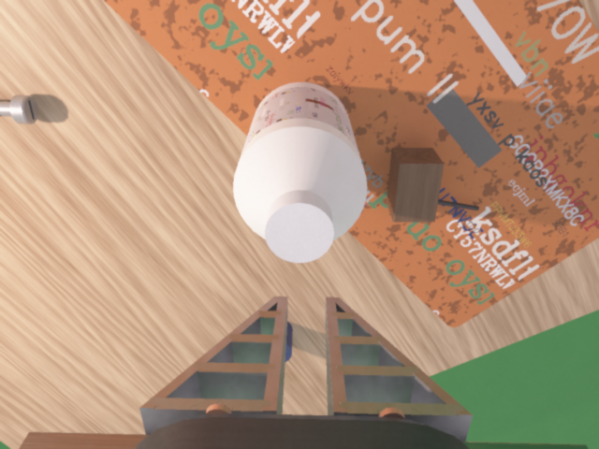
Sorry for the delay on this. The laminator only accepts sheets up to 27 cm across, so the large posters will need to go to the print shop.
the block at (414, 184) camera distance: 31 cm.
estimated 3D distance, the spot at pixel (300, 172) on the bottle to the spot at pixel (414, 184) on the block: 12 cm.
